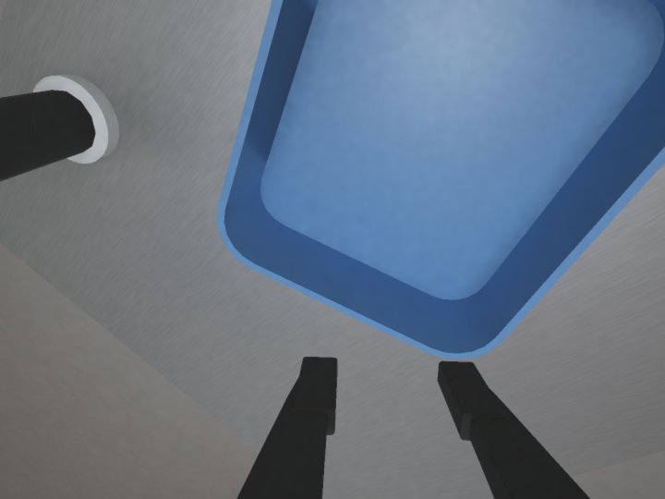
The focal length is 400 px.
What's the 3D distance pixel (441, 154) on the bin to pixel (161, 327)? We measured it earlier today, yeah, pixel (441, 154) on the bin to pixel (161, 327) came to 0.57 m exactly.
0.57 m
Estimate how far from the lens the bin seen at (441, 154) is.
around 0.467 m
